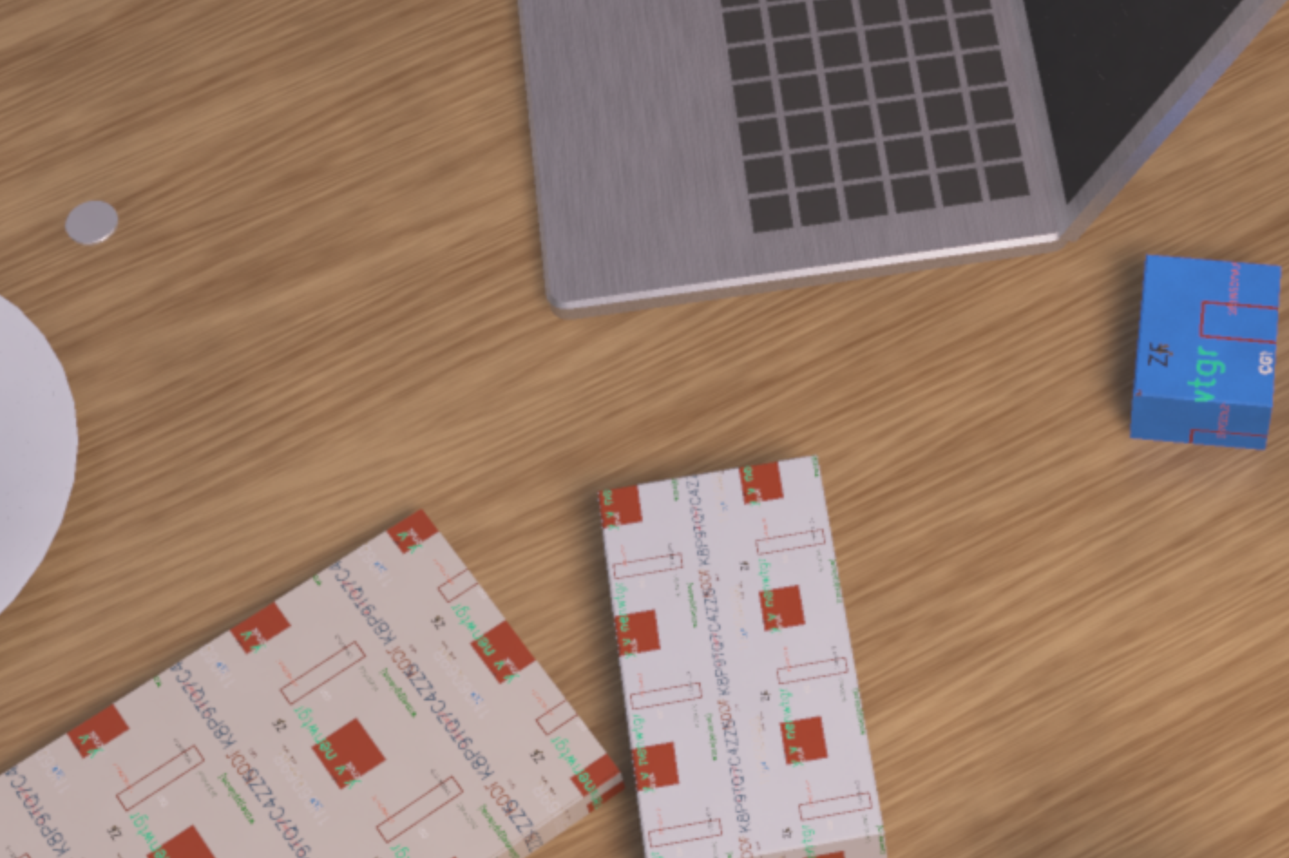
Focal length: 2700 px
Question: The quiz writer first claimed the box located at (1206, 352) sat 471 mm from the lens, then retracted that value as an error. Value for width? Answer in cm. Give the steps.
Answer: Depth ≈ 101.7 cm
Edges: (1137, 346), (1274, 358)
Span in pixels = √((1274 − 1137)² + (358 − 346)²) = 138 px
Physical span = depth × span in pixels / focal length = 101.7 × 138 / 2700 = 5.2 cm
